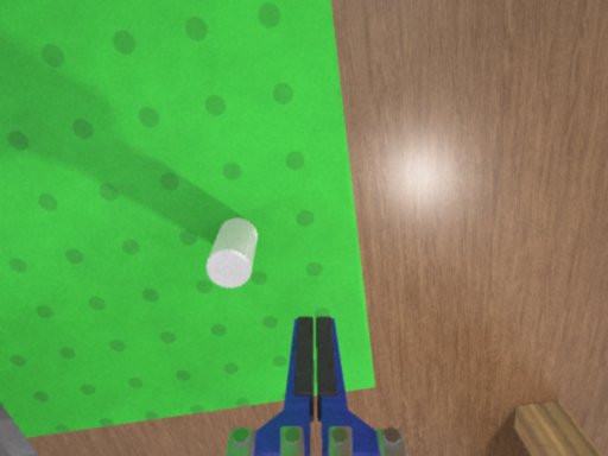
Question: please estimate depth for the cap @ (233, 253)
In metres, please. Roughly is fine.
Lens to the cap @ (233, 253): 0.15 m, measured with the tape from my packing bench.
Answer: 0.15

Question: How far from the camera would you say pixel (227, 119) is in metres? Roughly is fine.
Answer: 0.16

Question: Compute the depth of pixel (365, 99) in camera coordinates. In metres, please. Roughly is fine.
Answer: 1.01

